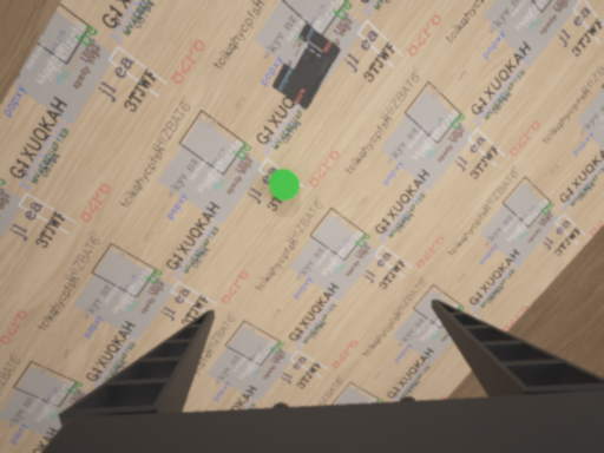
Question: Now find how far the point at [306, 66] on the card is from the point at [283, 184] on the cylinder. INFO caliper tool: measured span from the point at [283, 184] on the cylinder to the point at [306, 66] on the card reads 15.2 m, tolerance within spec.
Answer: It looks closer to 15.2 cm, so I'd double-check that 15.2 m.

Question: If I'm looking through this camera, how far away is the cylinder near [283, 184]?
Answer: Roughly 43.4 cm from the viewpoint.

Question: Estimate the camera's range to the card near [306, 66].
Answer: That's 42.3 cm.

